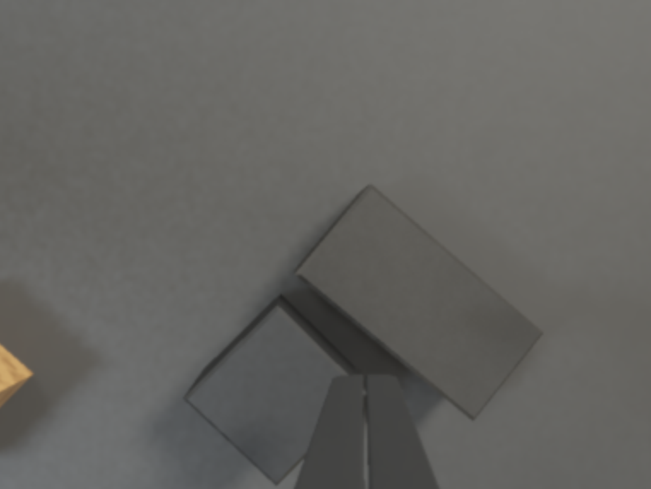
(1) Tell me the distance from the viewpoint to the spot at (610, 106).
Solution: about 0.206m
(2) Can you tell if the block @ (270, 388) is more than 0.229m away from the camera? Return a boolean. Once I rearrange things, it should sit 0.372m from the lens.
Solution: false
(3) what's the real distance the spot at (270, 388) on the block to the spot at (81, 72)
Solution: about 0.126m
